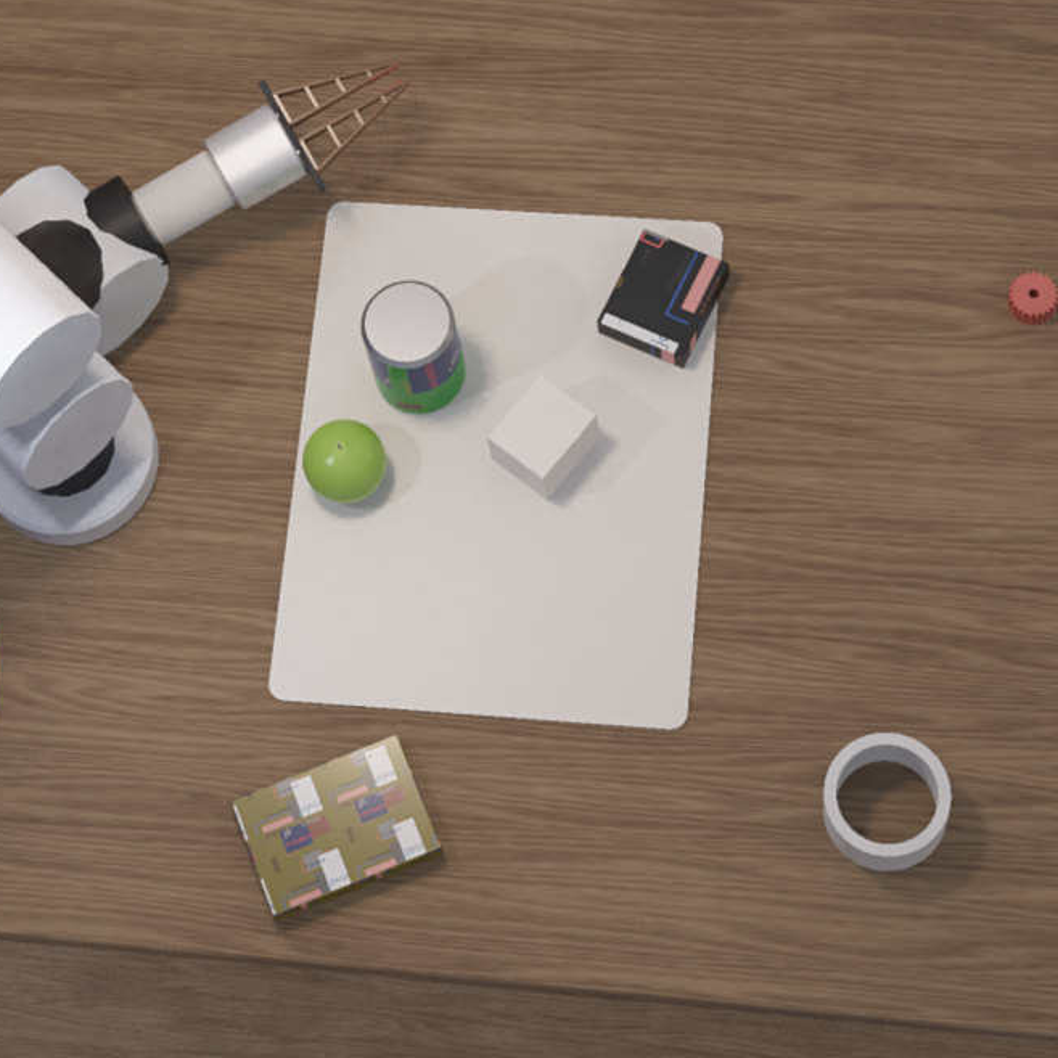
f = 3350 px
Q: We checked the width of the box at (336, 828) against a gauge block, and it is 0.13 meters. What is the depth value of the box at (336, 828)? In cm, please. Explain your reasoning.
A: Real size = 13.0 cm (your figure)
Edge pixels: (254, 861), (420, 794)
Apparent size = √((420 - 254)² + (861 - 794)²) = 179 px
Distance from the camera = focal length · real size / apparent size = 3350 · 13.0 / 179 = 243.3 cm
